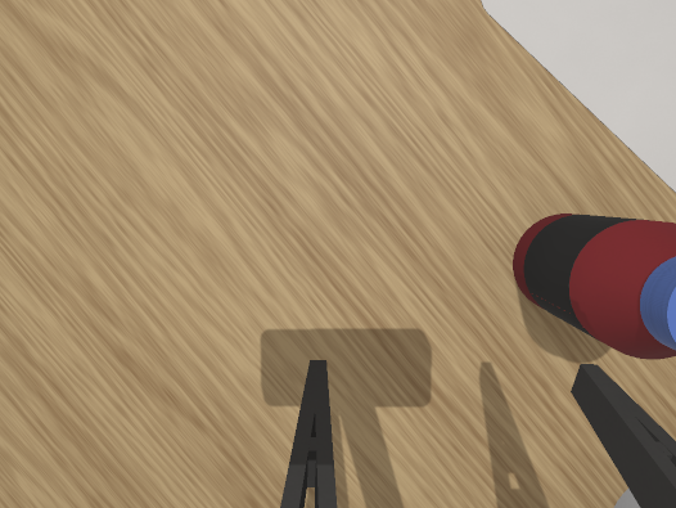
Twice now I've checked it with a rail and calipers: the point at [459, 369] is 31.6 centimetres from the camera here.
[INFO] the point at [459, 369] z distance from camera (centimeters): 31.6
